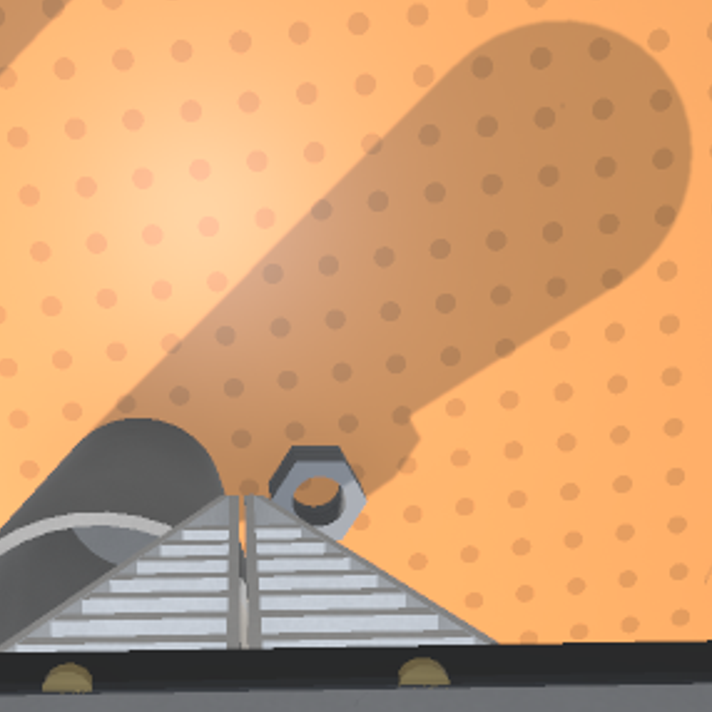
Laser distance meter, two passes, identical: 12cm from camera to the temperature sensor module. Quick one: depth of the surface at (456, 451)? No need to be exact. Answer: 27cm
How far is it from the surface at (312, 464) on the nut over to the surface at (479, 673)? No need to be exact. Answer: 17cm
